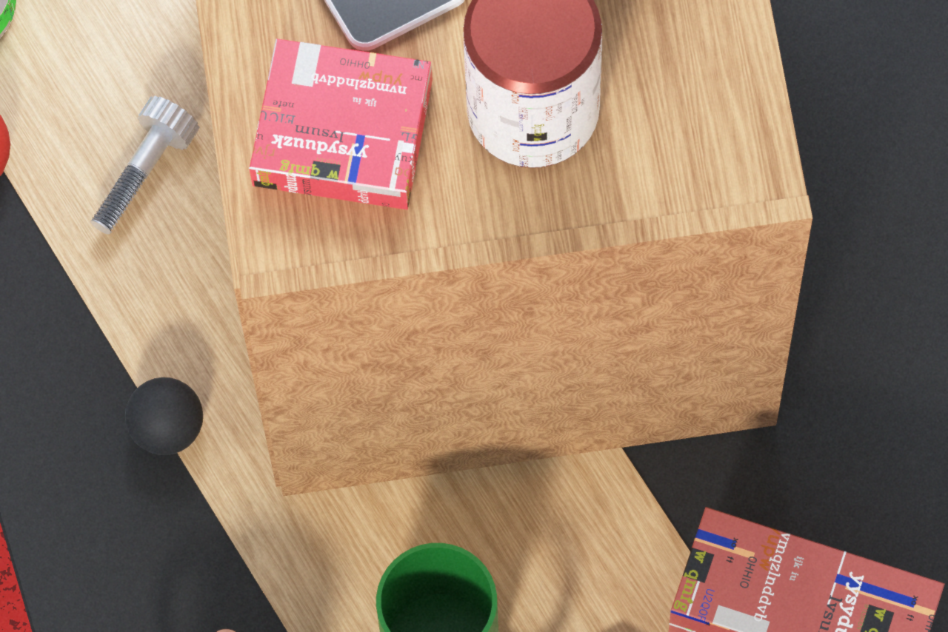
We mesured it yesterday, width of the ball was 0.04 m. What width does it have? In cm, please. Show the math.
Physical span = 4.0 cm, as given
No estimate is needed, so the answer is 4.0 cm.
